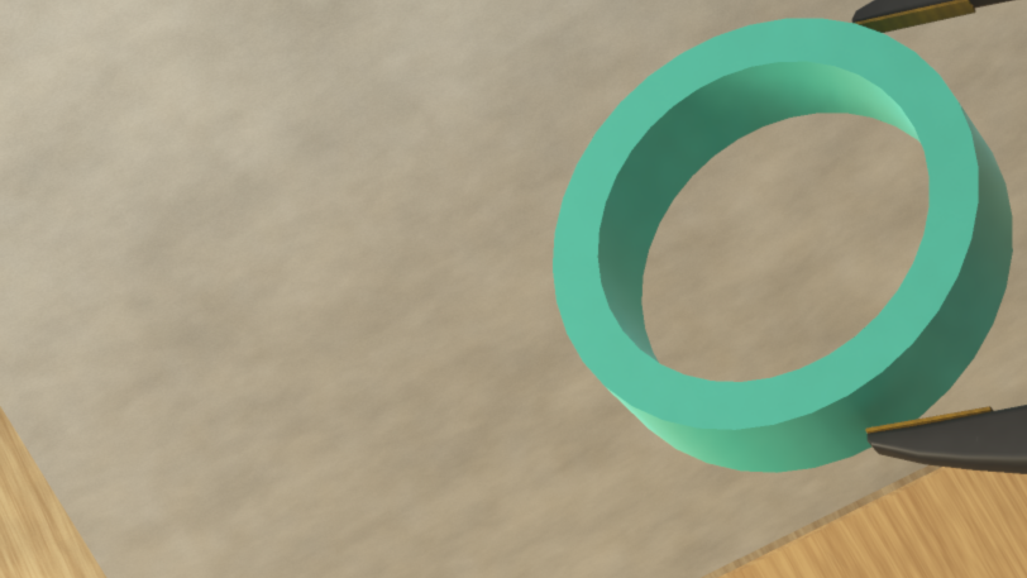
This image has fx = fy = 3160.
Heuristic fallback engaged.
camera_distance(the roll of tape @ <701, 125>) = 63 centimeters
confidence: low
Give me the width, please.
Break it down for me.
Depth ≈ 66.8 cm
Endpoints: (624, 405), (945, 84)
Span in pixels = √((945 − 624)² + (405 − 84)²) = 454 px
True span = depth × span in pixels / focal length = 66.8 × 454 / 3160 = 9.6 cm
